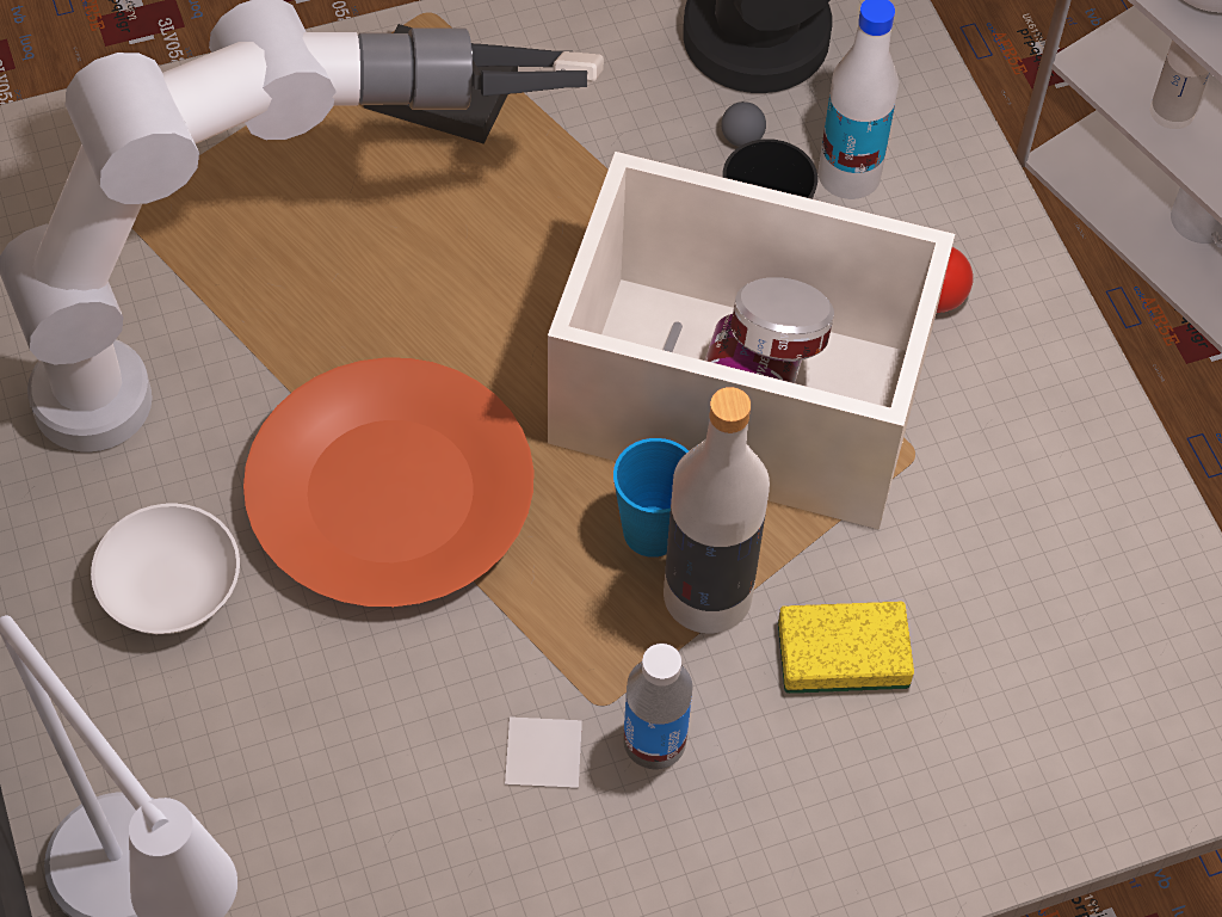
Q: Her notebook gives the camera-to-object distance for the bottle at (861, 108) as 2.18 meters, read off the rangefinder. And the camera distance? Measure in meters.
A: 2.18
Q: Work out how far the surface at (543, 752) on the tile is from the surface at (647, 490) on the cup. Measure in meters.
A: 0.25
